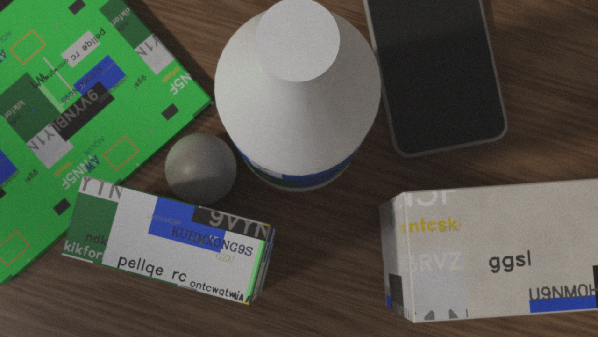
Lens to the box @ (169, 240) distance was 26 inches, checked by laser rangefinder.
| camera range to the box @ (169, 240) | 26 inches |
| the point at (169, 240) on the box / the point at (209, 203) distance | 7.9 inches |
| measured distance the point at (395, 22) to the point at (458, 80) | 2.6 inches |
